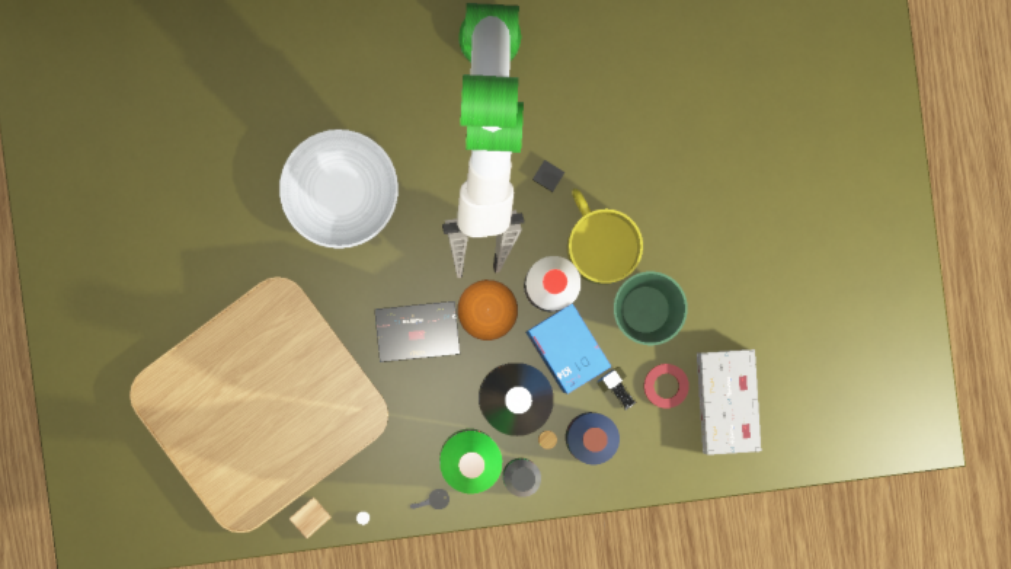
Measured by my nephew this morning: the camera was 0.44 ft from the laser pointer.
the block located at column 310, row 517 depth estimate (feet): 15
